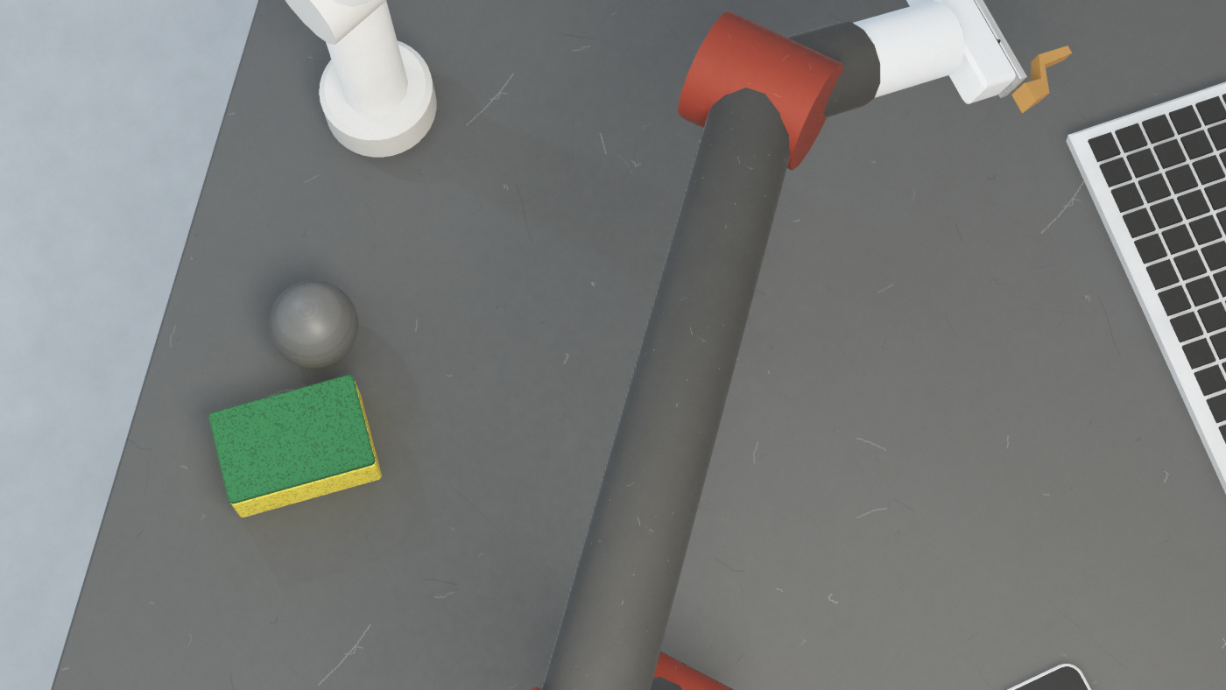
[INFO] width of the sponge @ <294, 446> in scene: 0.09 m
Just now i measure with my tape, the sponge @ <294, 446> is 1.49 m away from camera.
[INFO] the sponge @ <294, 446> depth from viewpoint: 1.49 m
